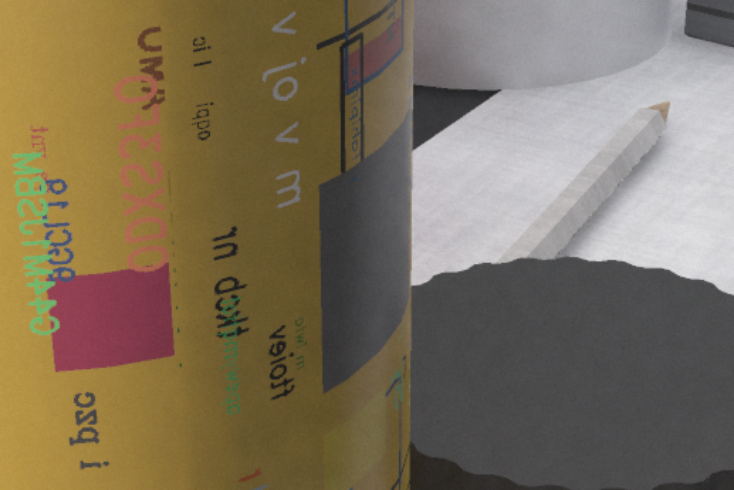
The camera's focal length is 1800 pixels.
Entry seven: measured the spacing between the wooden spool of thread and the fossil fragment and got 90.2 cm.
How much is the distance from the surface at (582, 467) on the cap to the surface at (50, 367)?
In the real scene, the surface at (582, 467) on the cap and the surface at (50, 367) are separated by 8 cm, point to point.
